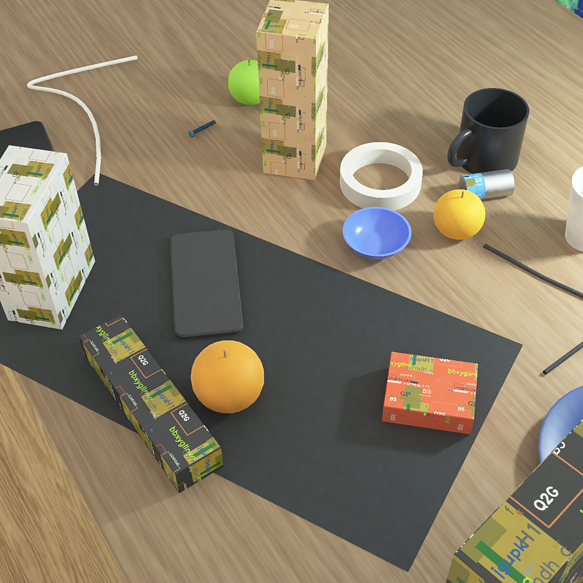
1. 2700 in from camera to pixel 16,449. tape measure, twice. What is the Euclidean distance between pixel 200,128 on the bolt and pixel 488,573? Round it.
31 in
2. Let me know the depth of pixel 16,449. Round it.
Roughly 79 in. The 2700 in figure must have the wrong number or unit.
